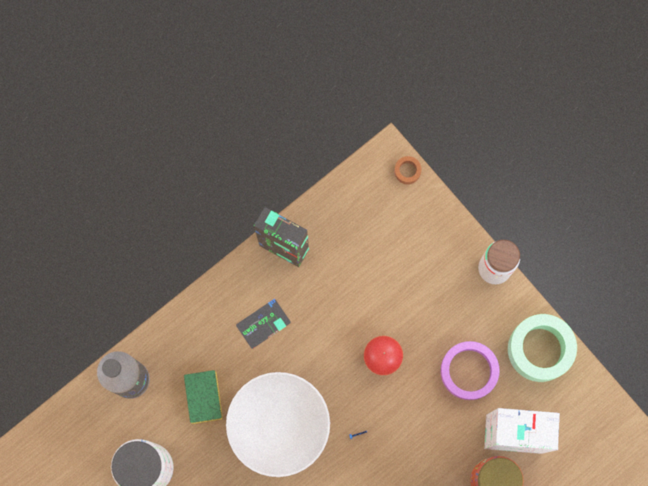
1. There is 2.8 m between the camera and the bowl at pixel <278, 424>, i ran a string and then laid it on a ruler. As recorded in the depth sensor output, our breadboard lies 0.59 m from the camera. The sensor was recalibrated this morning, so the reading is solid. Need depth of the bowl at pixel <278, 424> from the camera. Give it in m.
2.8
